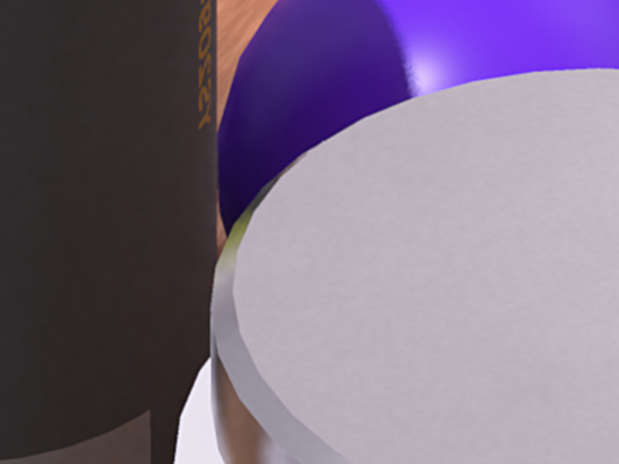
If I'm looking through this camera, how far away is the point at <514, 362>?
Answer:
37.9 centimetres
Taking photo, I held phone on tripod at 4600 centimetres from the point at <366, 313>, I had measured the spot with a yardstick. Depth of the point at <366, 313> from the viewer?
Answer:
That 4600 centimetres doesn't fit this picture. I'd estimate 38.5 centimetres.
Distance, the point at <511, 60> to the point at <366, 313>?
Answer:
17 centimetres
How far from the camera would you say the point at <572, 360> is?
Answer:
37.9 centimetres
